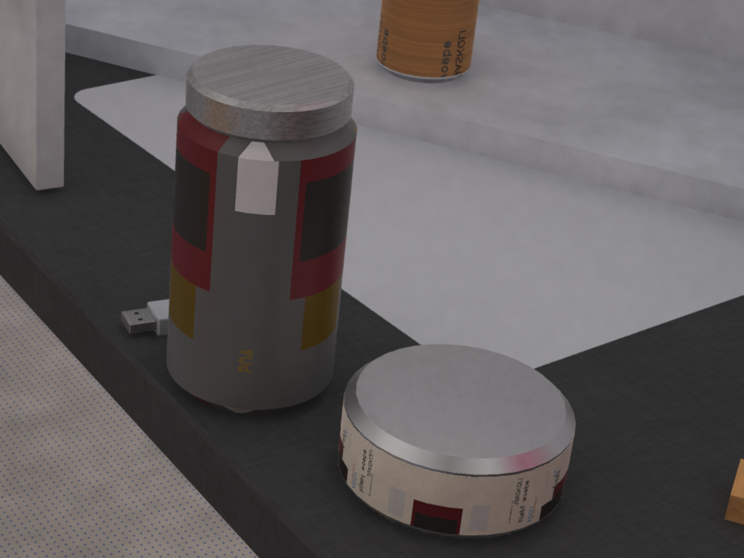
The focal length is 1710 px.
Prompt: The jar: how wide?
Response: 66 mm.

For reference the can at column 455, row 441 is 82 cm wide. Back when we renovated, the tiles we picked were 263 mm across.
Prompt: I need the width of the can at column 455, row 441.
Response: I think there's been a mix-up: it looks like 82 mm, not 82 cm.

